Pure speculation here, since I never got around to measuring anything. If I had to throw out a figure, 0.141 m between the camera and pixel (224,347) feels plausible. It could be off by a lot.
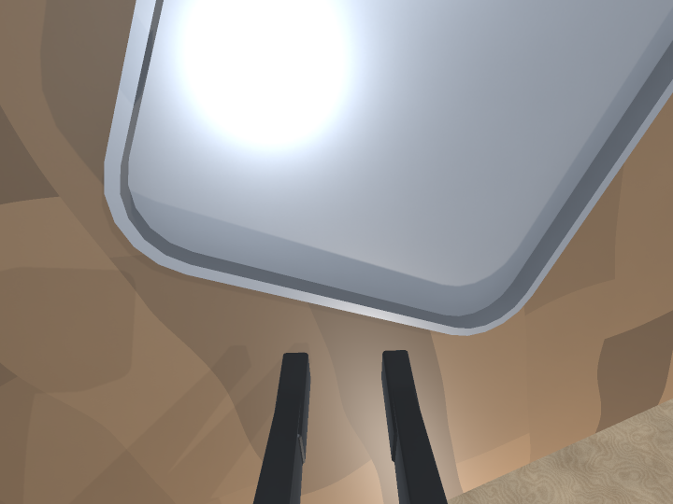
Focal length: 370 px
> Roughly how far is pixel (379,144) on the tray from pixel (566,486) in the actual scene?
0.516 m
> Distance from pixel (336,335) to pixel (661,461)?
0.508 m
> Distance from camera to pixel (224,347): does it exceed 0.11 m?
yes
